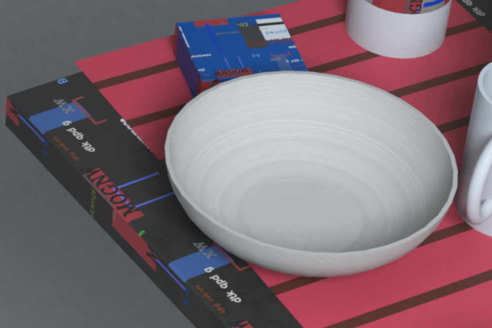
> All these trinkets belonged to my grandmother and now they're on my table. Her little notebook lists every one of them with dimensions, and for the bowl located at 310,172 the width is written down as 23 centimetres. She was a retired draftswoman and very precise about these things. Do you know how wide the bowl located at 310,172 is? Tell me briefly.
No need to estimate: it's 23 centimetres.
